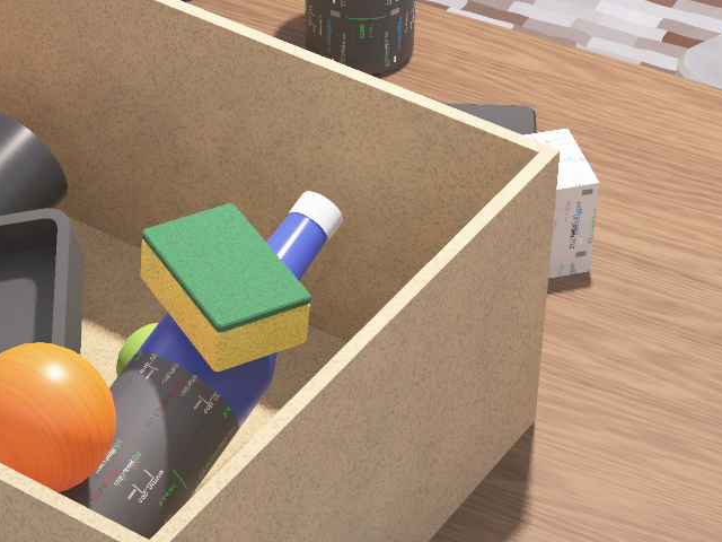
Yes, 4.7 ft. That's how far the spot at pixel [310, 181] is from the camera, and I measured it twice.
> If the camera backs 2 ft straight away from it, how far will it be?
6.7 ft
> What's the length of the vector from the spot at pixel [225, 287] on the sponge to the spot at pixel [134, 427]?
~0.3 ft
